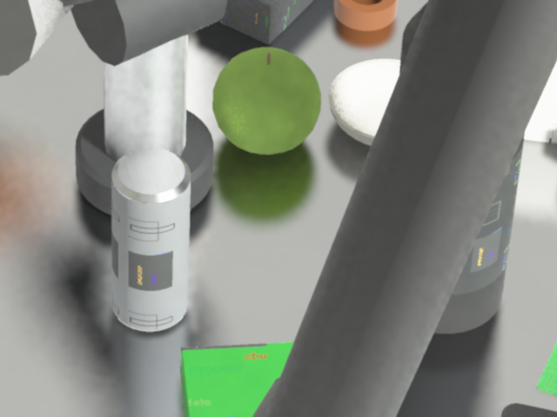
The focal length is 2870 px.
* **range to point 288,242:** 2.07 m.
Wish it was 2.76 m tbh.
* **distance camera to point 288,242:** 2.07 m.
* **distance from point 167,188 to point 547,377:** 0.3 m.
